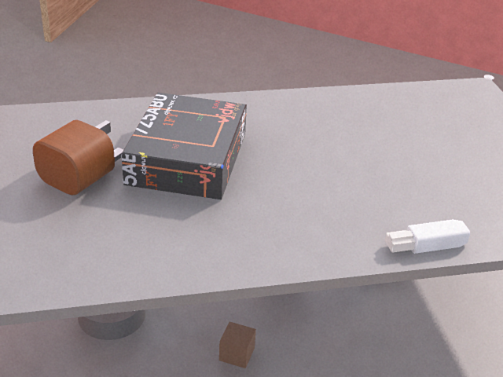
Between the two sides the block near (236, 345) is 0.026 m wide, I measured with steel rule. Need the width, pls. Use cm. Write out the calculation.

True size ≈ 2.6 cm (from the question)
So the width is 2.6 cm.
